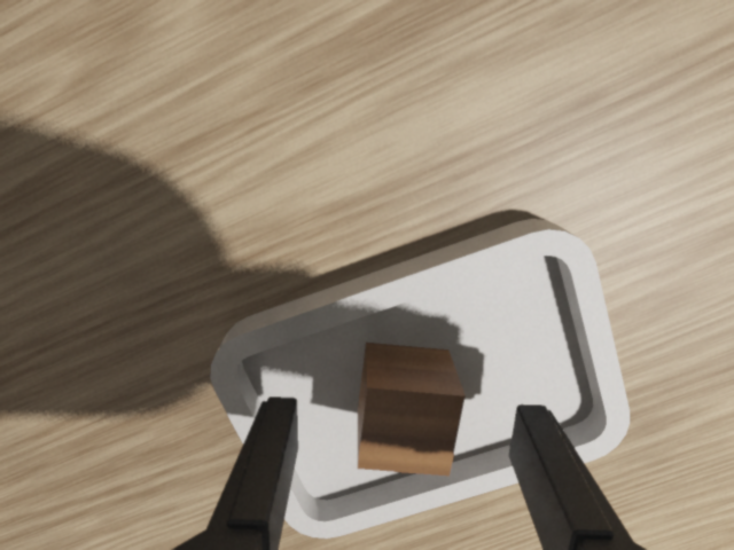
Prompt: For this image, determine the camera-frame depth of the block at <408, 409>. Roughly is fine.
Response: ~11 cm.

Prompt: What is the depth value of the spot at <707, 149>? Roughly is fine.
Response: ~12 cm.

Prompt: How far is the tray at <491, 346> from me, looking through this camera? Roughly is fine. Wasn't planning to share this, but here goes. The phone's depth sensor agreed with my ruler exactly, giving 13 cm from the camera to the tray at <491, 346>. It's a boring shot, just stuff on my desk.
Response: 13 cm.

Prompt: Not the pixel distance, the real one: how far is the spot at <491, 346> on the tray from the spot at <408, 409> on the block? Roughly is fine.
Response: ~3 cm.

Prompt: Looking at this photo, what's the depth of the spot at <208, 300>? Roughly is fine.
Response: ~13 cm.

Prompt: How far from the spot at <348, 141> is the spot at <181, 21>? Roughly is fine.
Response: ~4 cm.

